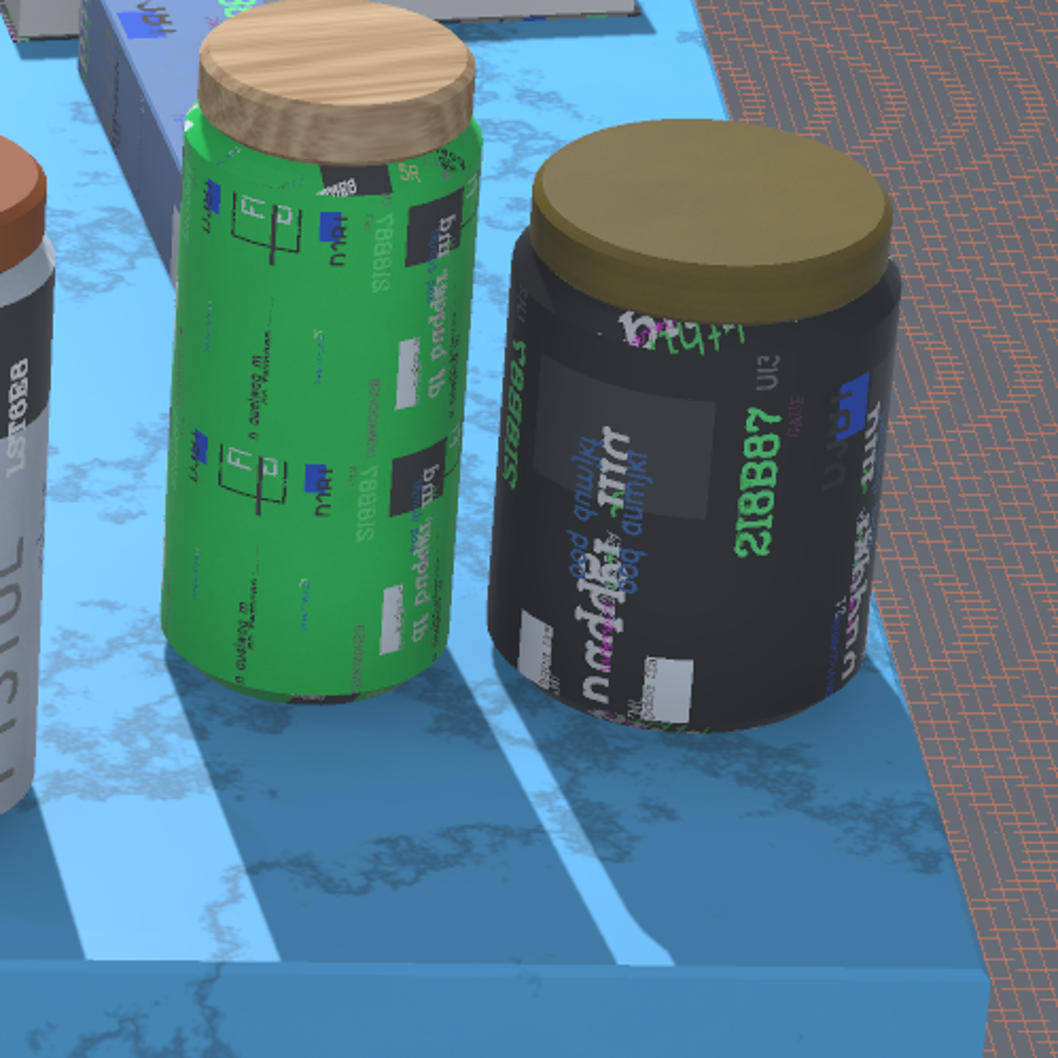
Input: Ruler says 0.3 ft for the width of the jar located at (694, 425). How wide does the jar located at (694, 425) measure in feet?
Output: 0.3
